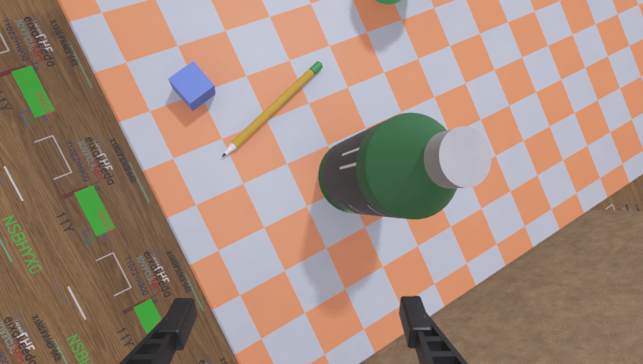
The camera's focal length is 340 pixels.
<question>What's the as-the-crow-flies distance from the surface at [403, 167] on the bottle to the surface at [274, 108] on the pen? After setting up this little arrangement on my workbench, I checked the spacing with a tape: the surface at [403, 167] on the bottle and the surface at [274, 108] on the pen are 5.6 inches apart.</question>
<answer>5.6 inches</answer>
